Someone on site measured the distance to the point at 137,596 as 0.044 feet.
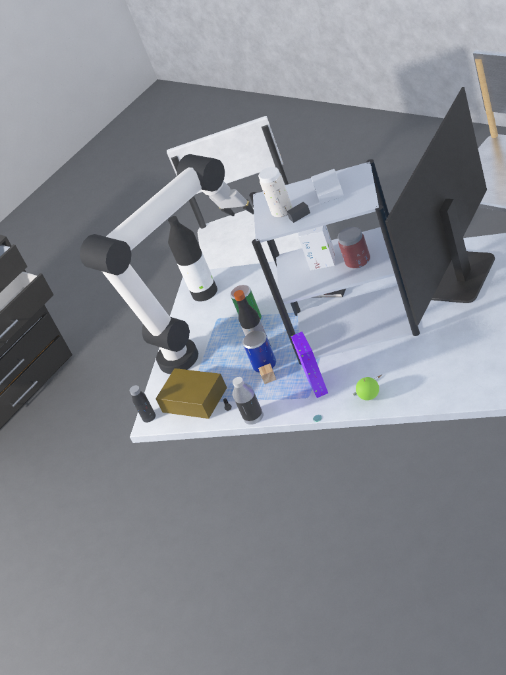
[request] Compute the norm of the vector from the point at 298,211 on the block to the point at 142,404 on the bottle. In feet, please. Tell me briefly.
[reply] Around 2.5 feet.
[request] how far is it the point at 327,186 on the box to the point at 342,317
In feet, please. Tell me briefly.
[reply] Looks like 1.6 feet.
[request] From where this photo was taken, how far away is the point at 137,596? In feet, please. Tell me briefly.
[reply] Roughly 14 feet. The 0.044 feet figure must have the wrong number or unit.
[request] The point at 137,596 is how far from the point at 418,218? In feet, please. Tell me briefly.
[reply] 5.9 feet
